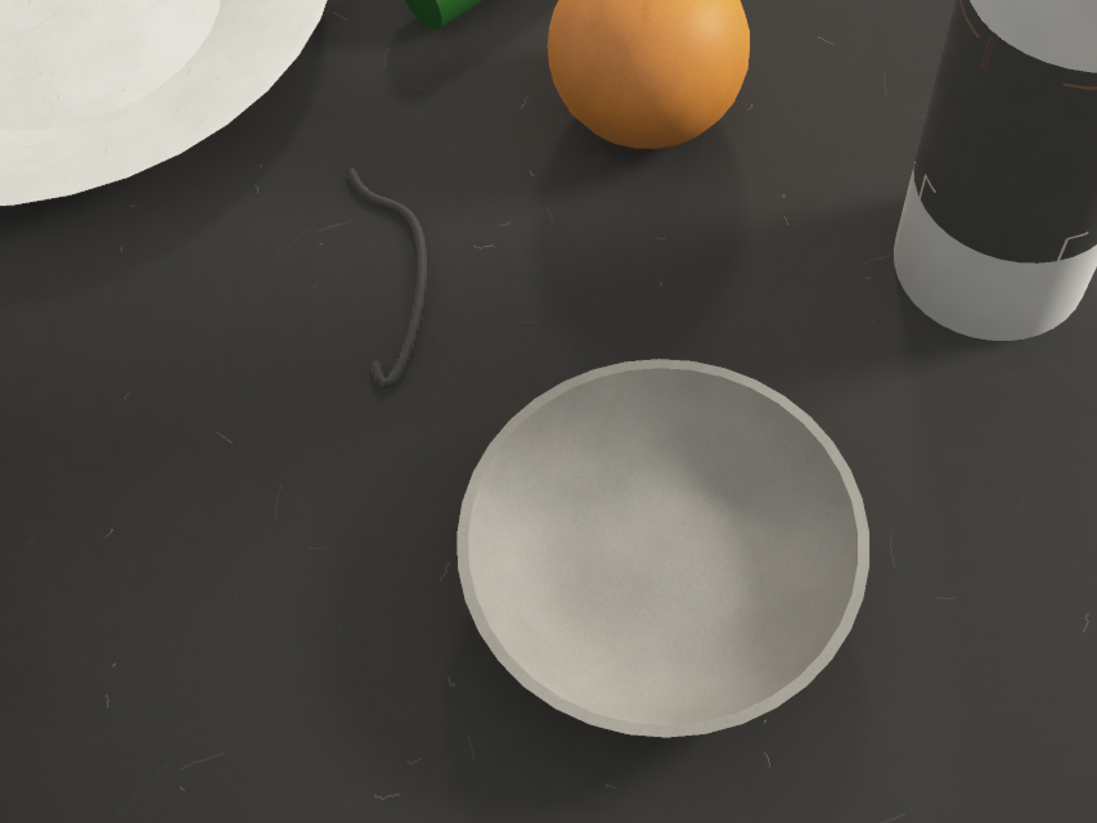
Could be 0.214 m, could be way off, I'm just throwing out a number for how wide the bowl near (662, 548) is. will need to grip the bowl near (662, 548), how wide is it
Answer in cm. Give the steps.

Depth ~ 36.3 cm
Edges: (458, 548), (868, 548)
Size in the image = 868 - 458 = 410 px
Focal length ~ 1390 px
Real size = depth * size in the image / focal length = 36.3 * 410 / 1390 = 10.7 cm
